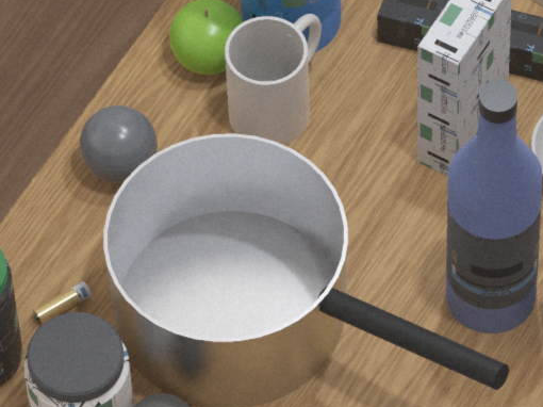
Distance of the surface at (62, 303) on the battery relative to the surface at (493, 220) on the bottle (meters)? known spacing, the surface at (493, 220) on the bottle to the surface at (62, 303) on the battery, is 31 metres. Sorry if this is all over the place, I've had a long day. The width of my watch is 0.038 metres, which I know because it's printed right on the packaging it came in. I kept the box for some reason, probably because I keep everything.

About 0.39 metres, going by the photo. Is 31 metres a typo?

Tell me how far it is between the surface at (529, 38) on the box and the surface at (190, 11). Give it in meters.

Approx. 0.29 metres

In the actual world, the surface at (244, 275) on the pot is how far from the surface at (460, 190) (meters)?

Approx. 0.26 metres

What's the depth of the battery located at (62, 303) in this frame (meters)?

Approx. 3.51 metres

